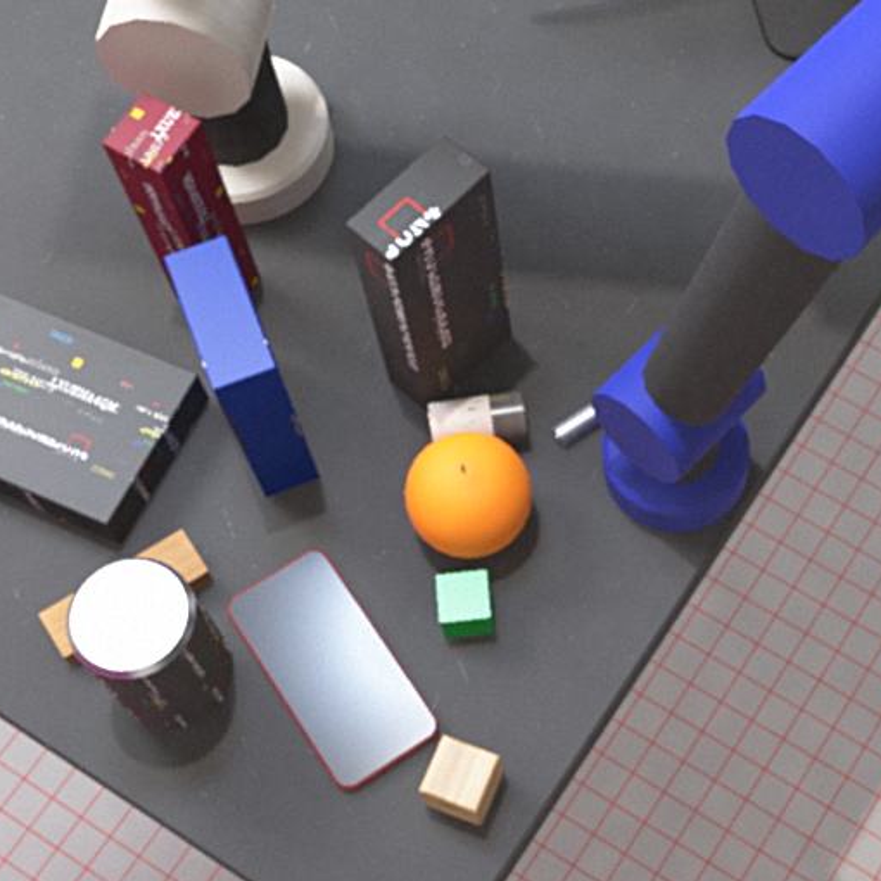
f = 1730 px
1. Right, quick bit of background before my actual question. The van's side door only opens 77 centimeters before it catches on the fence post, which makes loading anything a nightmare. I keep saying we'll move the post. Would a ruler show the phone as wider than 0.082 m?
No.
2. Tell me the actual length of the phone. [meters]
0.148
